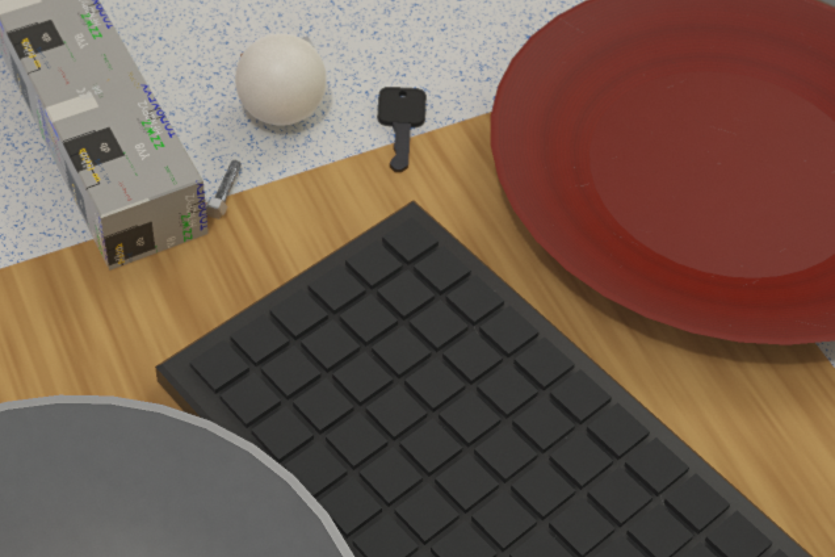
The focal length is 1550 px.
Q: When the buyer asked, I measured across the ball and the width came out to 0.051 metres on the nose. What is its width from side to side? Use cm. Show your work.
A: Real size = 5.1 cm (given)
There's nothing to calculate: the width is 5.1 cm.
